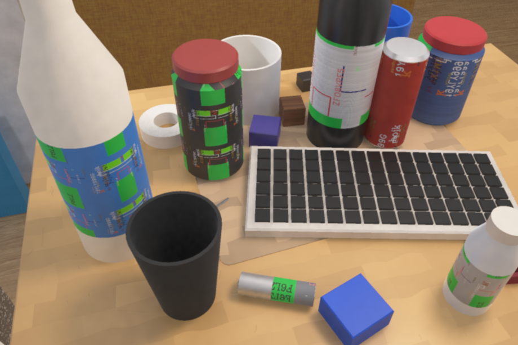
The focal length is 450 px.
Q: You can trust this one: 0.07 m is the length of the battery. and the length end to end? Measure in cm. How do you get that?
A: Real size = 7.0 cm (given)
So the length is 7.0 cm.
